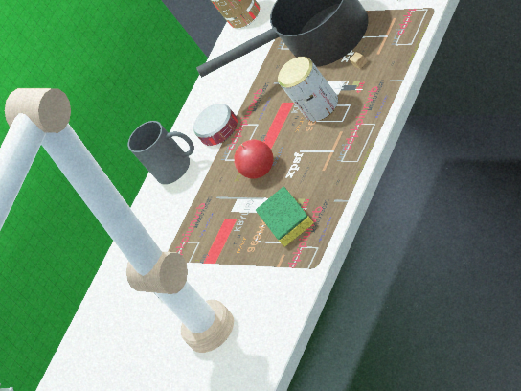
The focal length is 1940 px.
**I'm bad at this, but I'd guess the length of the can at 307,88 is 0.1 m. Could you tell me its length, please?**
~0.12 m

